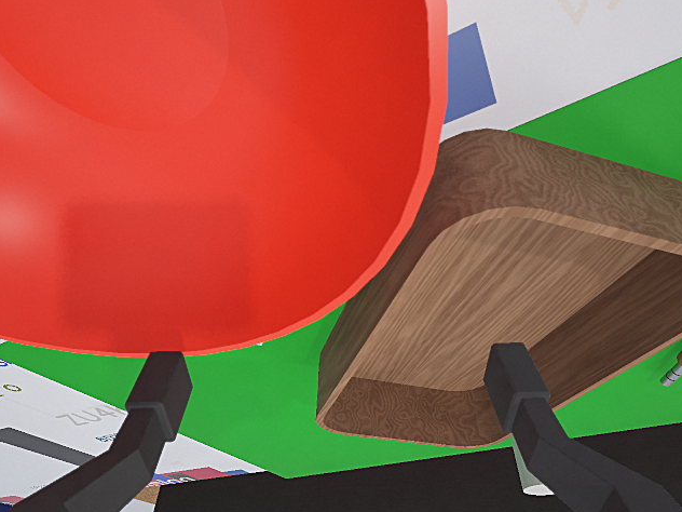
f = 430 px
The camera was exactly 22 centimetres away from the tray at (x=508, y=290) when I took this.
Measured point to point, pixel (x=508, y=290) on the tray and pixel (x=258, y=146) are 14.7 centimetres apart.
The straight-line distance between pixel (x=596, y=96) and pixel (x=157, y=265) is 16.8 centimetres.
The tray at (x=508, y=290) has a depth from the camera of 22 centimetres.
